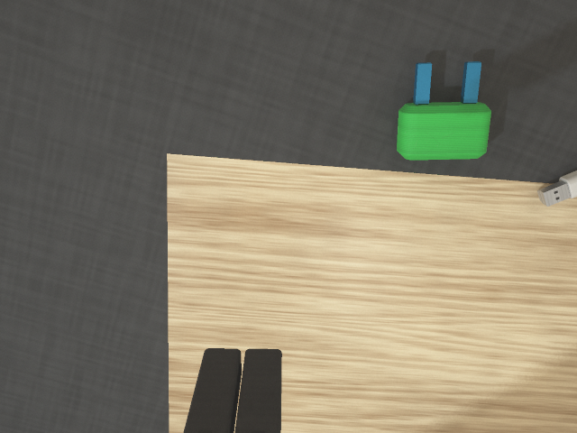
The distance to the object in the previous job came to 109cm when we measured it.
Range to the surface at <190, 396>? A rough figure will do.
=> 29cm
